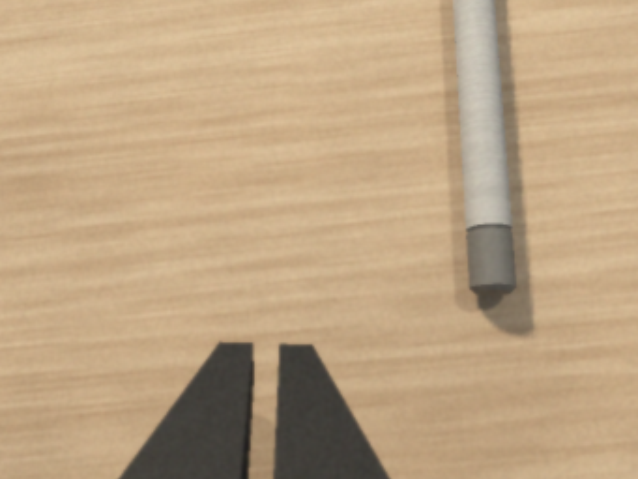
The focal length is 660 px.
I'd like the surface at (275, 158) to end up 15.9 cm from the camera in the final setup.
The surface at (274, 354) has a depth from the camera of 13.4 cm.
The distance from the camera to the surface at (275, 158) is 14.4 cm.
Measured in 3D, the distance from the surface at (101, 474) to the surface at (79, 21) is 10.2 cm.
